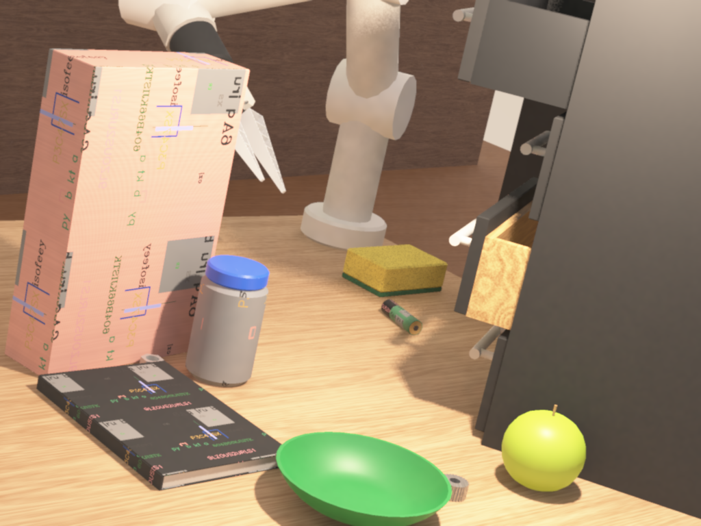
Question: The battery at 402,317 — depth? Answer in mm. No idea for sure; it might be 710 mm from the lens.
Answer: 1566 mm

